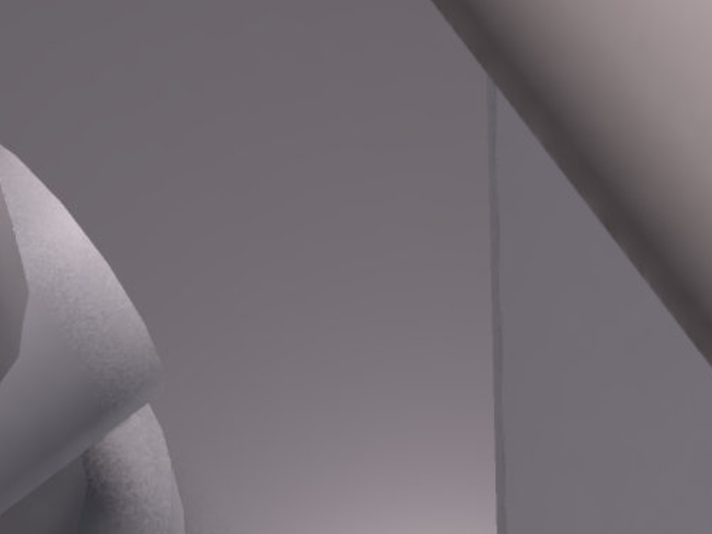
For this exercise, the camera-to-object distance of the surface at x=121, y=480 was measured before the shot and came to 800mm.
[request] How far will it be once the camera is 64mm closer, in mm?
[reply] 736mm
